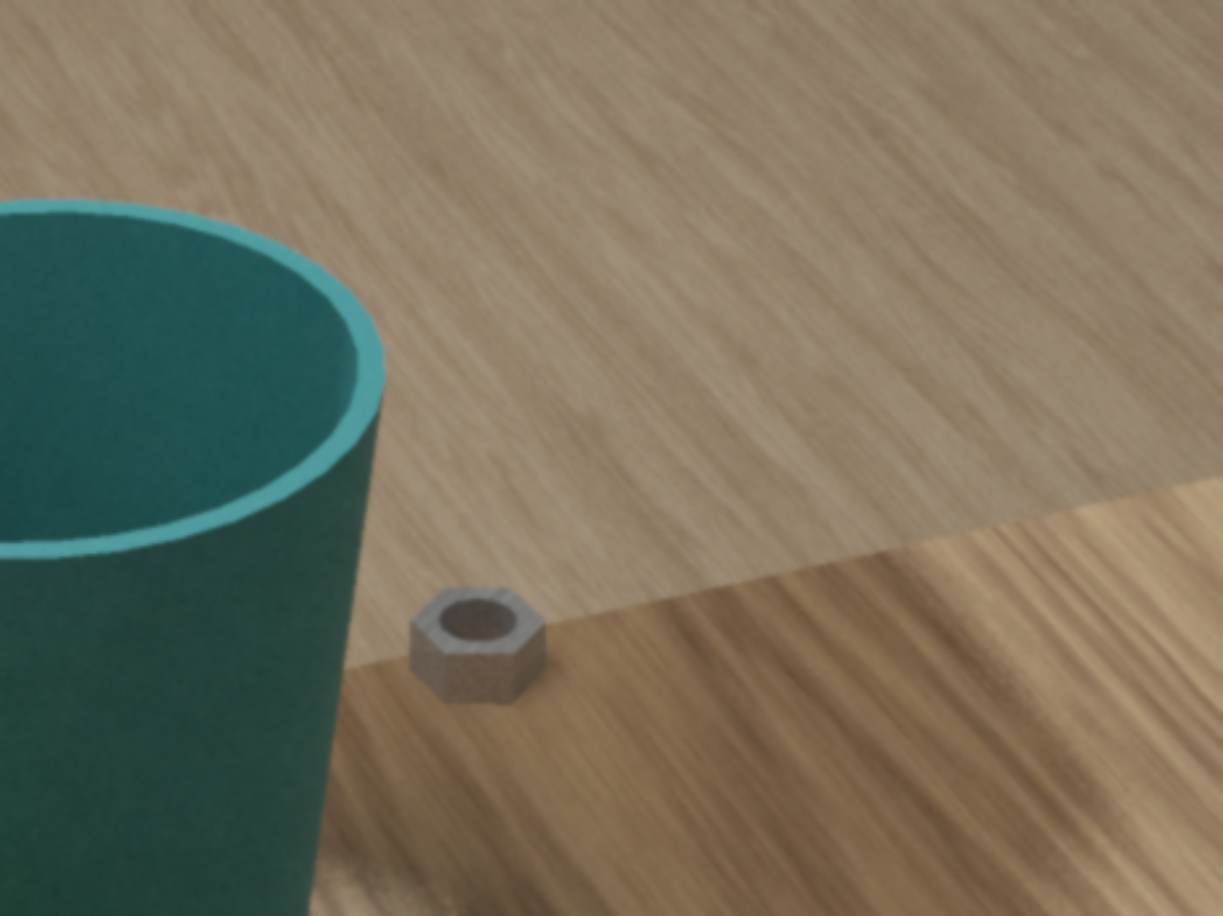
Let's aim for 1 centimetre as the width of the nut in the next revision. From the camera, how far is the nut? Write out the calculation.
Real span: about 1.8 cm
Edge pixels: (410, 645), (544, 645)
Span in pixels = 544 - 410 = 134 px
Focal length: about 4930 px
Depth = focal length * real span / span in pixels = 4930 * 1.8 / 134 = 66.2 cm
